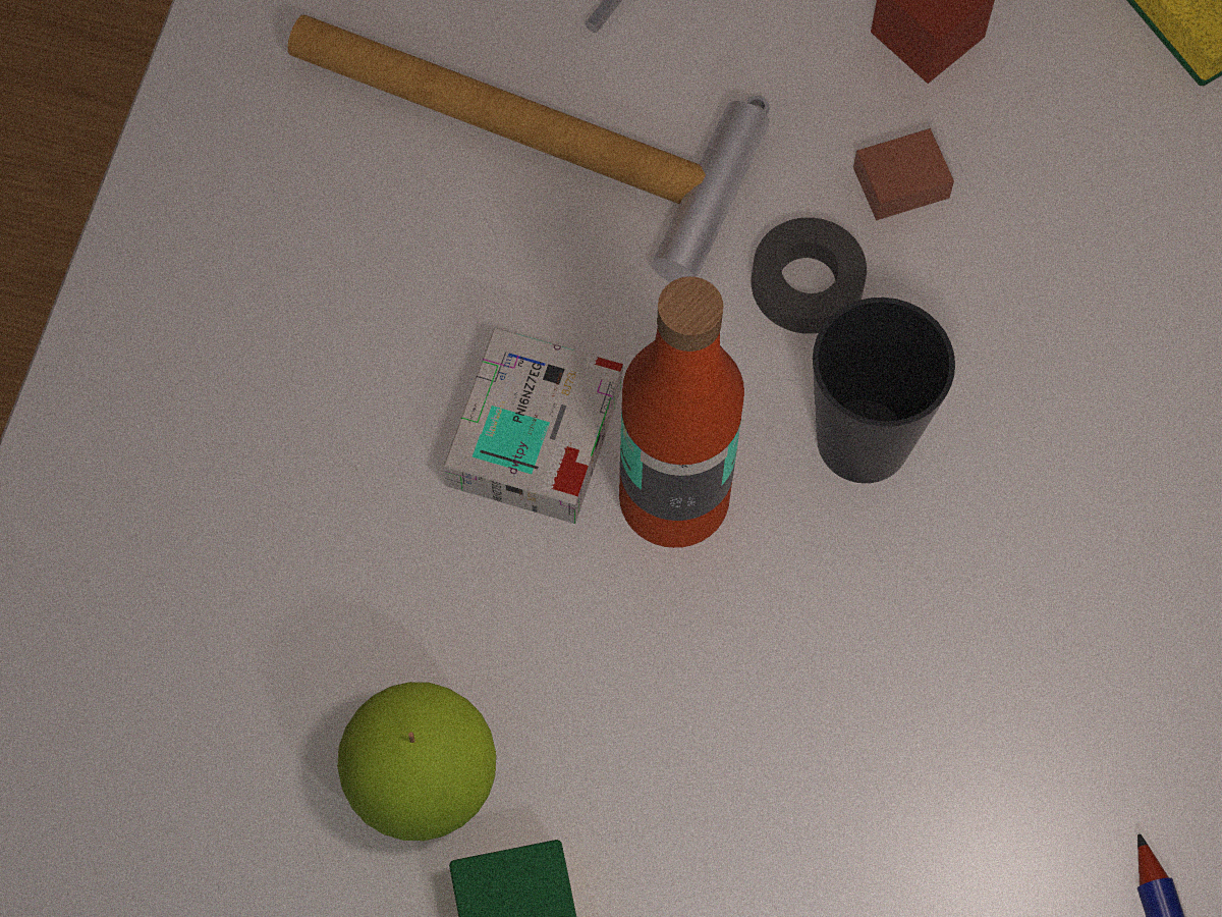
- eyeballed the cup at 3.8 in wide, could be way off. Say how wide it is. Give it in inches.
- about 2.8 in
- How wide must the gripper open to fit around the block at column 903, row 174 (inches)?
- about 1.9 in
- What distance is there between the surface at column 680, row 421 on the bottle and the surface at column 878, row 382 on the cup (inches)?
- about 7.5 in
